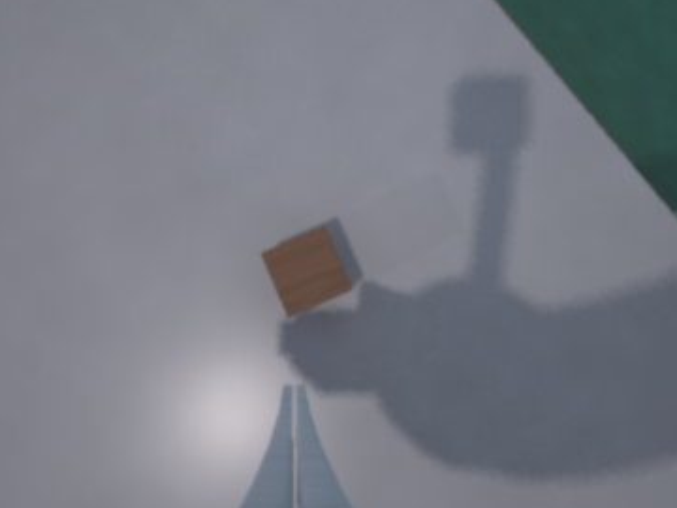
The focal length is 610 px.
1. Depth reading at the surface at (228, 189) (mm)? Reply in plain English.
It's roughly 334 mm from the lens.
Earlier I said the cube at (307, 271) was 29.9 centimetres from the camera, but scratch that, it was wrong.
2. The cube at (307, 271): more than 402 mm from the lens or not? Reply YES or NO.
NO
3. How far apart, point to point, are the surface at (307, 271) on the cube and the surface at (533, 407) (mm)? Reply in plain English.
Around 138 mm.
